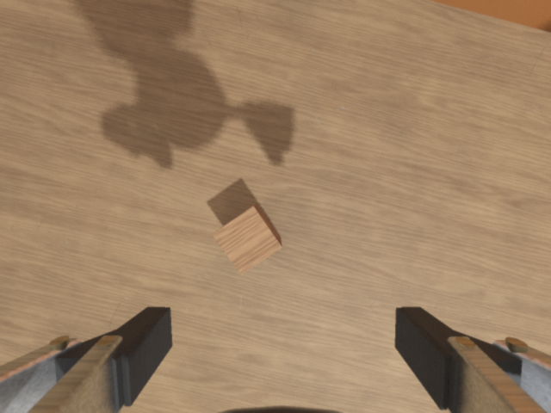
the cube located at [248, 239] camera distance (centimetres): 19.7
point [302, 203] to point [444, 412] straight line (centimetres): 29.8
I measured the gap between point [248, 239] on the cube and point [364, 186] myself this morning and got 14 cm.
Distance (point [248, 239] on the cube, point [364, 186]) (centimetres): 14
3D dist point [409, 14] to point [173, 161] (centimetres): 29.5
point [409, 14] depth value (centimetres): 23
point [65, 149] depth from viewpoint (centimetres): 23.7
